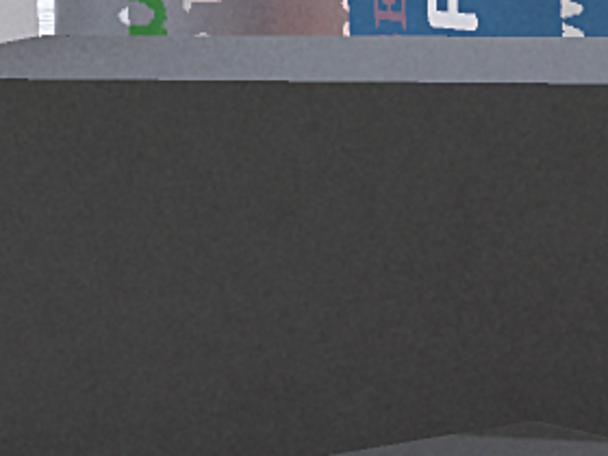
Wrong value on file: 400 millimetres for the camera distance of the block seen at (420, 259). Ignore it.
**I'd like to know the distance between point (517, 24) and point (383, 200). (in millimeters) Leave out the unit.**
199

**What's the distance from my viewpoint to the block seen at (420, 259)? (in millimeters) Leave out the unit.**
352

